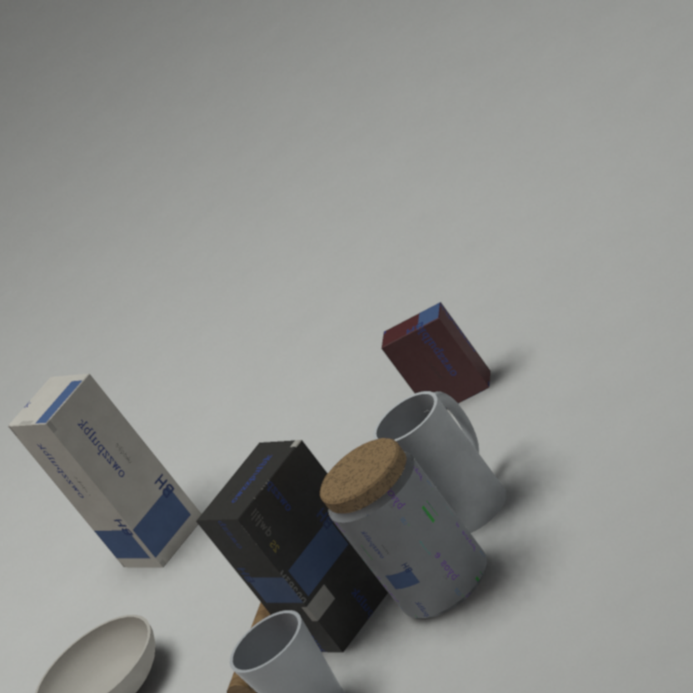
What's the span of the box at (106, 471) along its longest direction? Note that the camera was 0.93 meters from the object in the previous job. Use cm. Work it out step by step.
Distance from the camera ≈ 290.3 cm
Opposite edges: (40, 389), (174, 553)
Apparent size = √((174 - 40)² + (553 - 389)²) = 212 px
Focal length ≈ 3020 px
True size = distance from the camera · apparent size / focal length = 290.3 · 212 / 3020 = 20.4 cm
